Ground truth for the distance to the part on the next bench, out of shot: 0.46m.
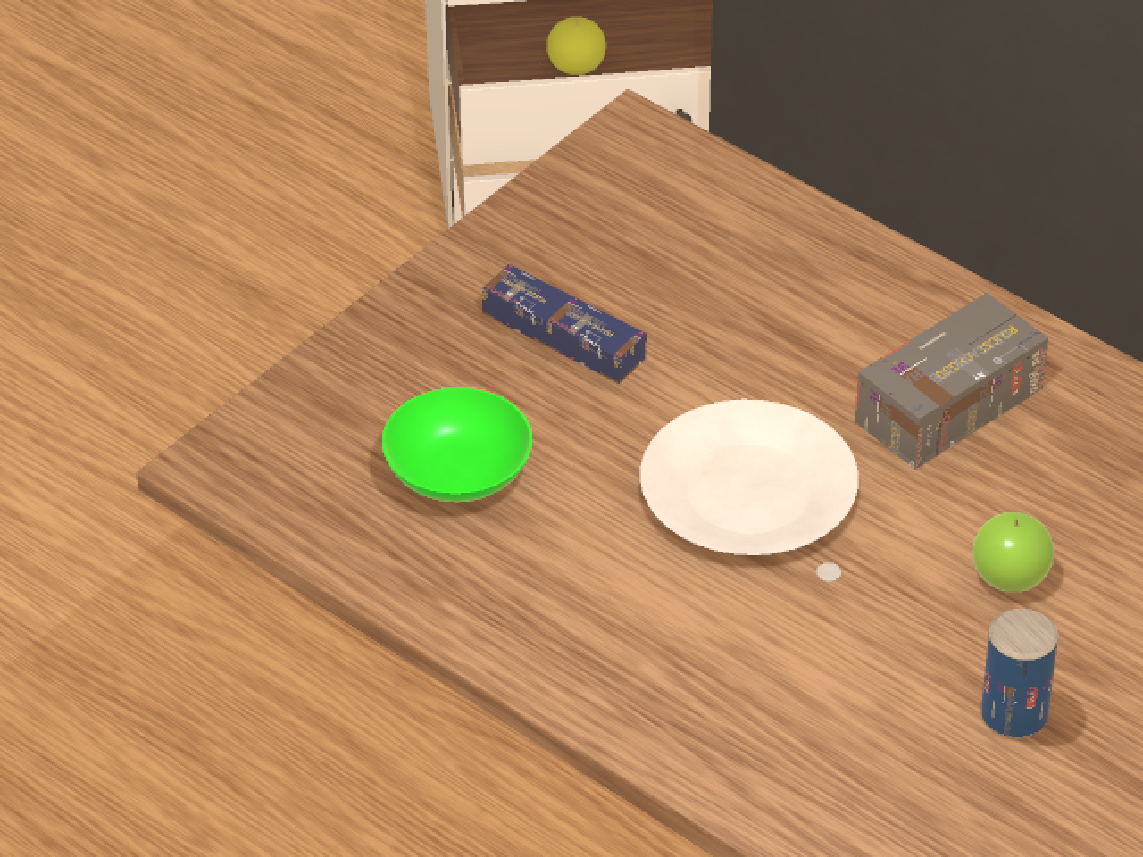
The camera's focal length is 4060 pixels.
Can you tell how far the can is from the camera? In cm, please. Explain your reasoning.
True span ≈ 6.3 cm
Edges: (986, 669), (1052, 676)
Span in the image = √((1052 − 986)² + (676 − 669)²) = 66 px
Distance from the camera = focal length × true span ÷ span in the image = 4060 × 6.3 ÷ 66 = 387.5 cm
